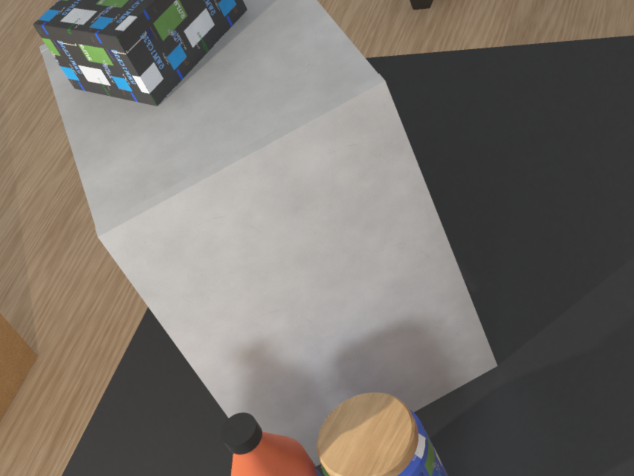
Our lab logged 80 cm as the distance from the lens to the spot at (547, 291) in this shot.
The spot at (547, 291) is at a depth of 80 cm.
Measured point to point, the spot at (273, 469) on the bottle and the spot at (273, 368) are 9 cm apart.
